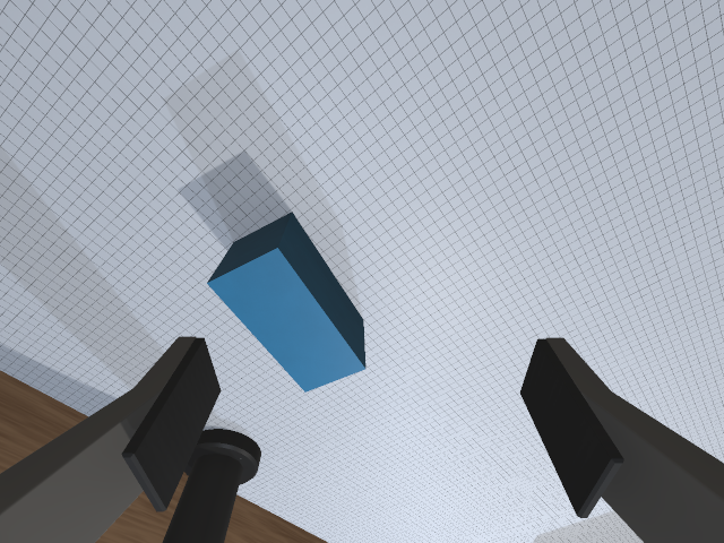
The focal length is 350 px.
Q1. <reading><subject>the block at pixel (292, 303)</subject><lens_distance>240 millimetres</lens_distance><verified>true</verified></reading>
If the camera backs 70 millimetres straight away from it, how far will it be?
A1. 310 millimetres

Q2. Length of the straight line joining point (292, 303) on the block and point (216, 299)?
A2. roughly 109 millimetres

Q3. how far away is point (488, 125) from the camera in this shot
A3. roughly 241 millimetres

